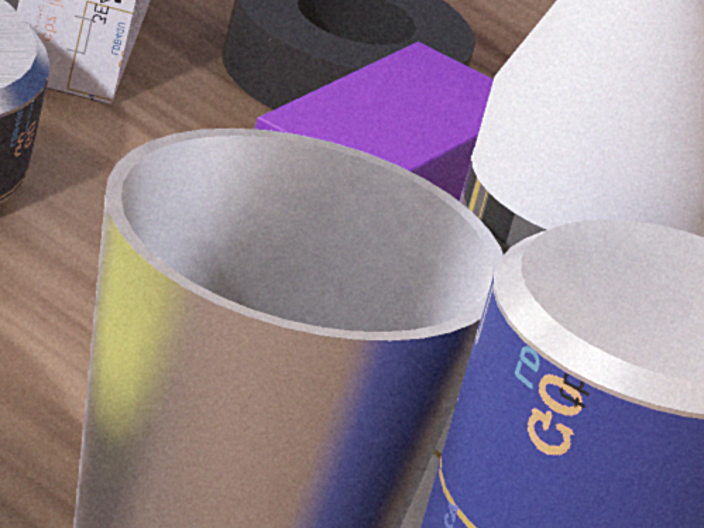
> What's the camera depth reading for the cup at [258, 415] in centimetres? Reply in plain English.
I'd estimate 75.6 cm.
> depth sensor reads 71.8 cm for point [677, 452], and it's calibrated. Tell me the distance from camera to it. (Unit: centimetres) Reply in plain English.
Based on your figure, 71.8 cm.
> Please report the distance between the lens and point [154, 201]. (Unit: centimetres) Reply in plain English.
79.9 cm.
